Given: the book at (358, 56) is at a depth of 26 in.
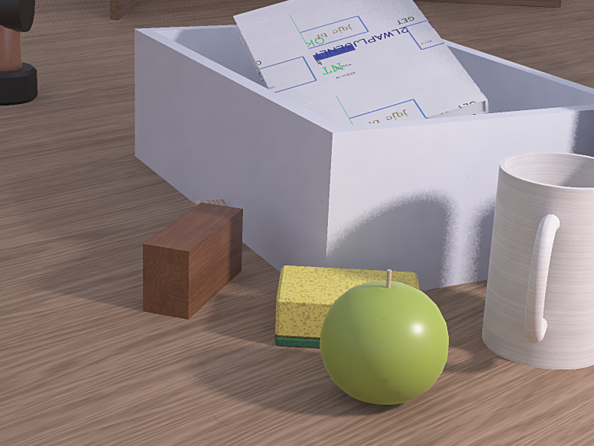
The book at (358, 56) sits 26 in from the camera.
